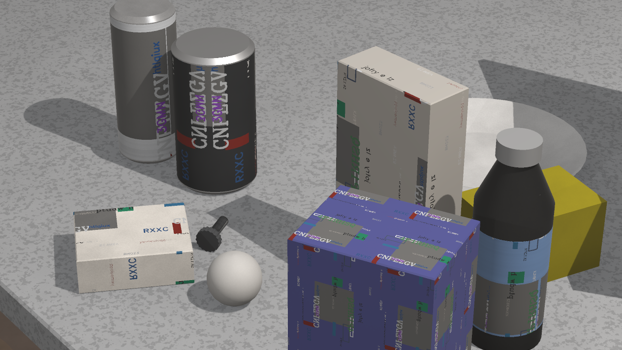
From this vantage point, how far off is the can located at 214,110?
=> Depth: 113.6 cm.
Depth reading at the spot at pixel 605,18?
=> Roughly 148.5 cm from the viewpoint.
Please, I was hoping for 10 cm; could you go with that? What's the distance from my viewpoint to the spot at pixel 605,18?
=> 148.5 cm, roughly.
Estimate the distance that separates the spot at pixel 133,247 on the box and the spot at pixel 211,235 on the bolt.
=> Around 6.8 cm, point to point.
